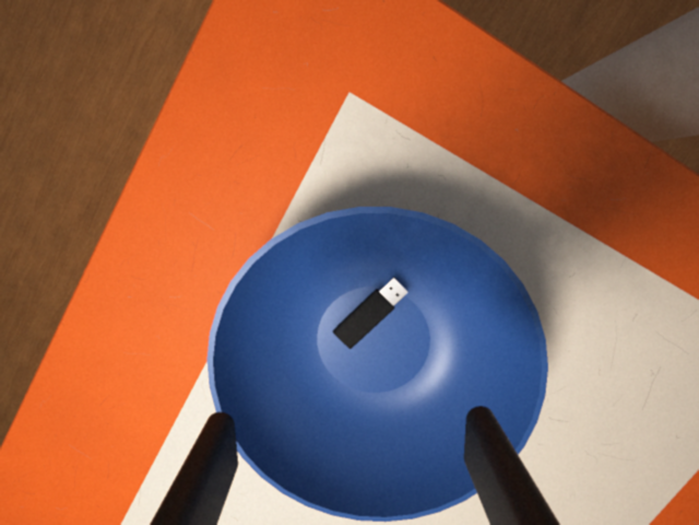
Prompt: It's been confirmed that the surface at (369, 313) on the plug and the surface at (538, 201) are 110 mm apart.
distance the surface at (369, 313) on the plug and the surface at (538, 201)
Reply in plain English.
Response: From what you told me, 110 mm.

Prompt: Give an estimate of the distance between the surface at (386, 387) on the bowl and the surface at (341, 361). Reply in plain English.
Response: It comes to 31 mm.

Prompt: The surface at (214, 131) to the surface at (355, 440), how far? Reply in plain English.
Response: It comes to 192 mm.

